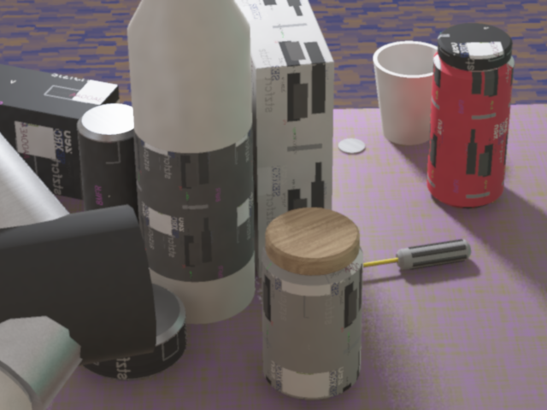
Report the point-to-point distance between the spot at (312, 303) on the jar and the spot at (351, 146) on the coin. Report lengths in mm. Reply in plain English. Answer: About 369 mm.
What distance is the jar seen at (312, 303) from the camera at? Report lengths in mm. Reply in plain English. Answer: Close to 1128 mm.
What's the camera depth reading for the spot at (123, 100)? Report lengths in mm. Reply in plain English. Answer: It's 3110 mm away.
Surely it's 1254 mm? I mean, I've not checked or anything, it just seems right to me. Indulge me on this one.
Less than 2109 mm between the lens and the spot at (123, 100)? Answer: no
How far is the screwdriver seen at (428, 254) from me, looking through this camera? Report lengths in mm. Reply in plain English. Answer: Approximately 1311 mm.
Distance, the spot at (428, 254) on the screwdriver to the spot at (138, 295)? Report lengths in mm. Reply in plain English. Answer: That's roughly 392 mm.
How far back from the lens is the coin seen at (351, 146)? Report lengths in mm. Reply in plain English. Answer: About 1474 mm from the camera.
